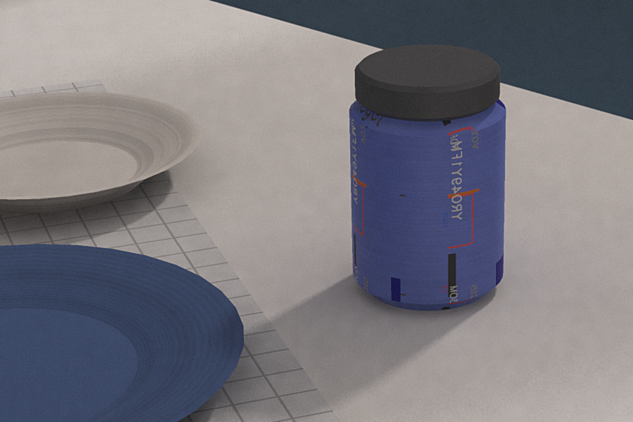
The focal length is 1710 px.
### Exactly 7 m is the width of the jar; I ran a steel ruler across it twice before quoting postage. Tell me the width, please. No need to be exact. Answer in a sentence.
I think there's been a mix-up: it looks like 7 cm, not 7 m.

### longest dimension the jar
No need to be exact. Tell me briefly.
Estimated 12 cm.

